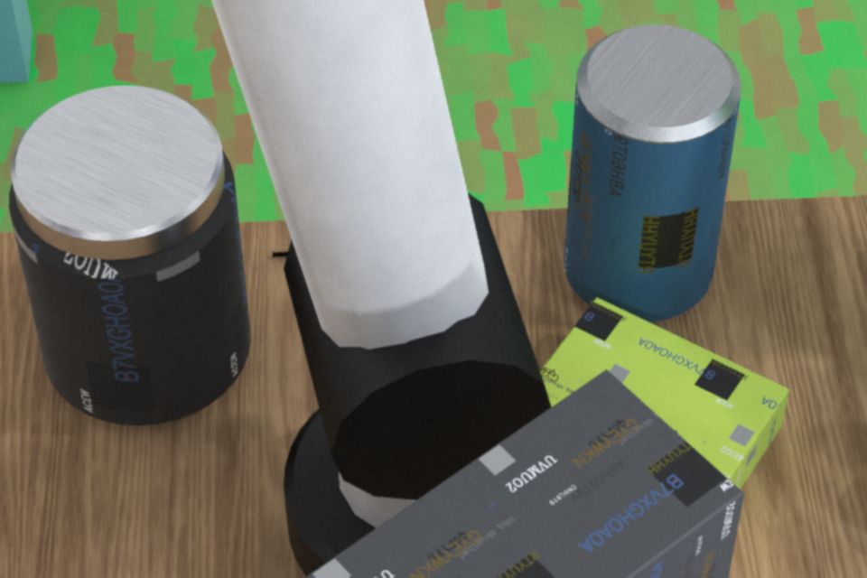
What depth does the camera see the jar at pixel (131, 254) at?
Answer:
around 83.8 centimetres
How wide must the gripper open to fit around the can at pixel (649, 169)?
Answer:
around 6.4 centimetres
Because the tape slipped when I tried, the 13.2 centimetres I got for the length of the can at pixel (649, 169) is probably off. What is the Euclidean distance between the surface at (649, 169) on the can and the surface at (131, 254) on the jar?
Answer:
around 20.7 centimetres
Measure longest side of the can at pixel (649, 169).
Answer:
around 12.6 centimetres
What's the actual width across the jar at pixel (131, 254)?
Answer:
around 8.7 centimetres
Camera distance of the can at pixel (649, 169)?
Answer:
around 87.7 centimetres
